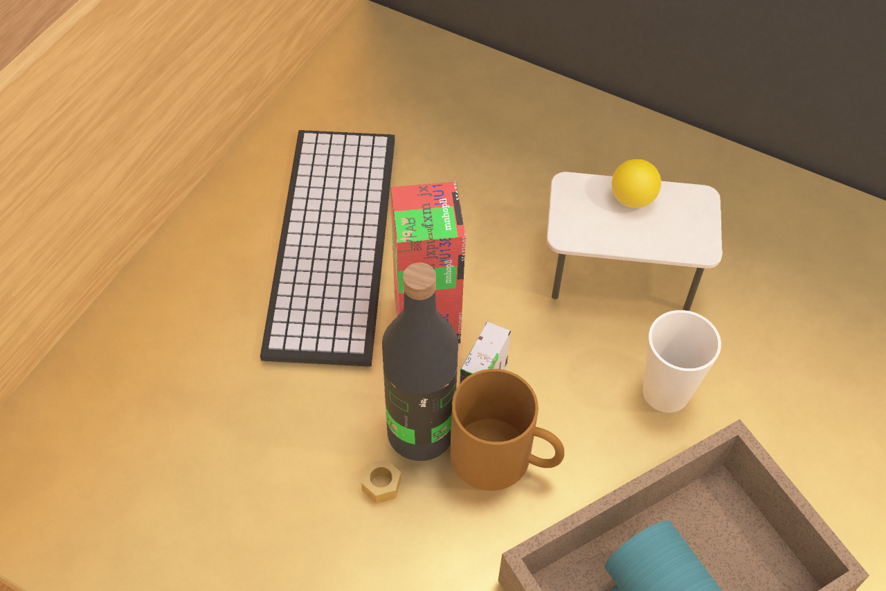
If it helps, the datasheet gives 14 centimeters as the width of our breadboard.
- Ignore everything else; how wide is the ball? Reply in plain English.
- Width-wise, the ball comes in at 5.5 centimeters.
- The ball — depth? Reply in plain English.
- Measured from the camera, the ball is 126 centimeters away.
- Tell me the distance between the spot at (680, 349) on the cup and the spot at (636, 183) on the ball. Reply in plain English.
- Straight-line distance, the spot at (680, 349) on the cup to the spot at (636, 183) on the ball: 19.5 centimeters.
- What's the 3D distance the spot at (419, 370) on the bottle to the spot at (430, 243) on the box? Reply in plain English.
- From the spot at (419, 370) on the bottle to the spot at (430, 243) on the box it is 14.8 centimeters.
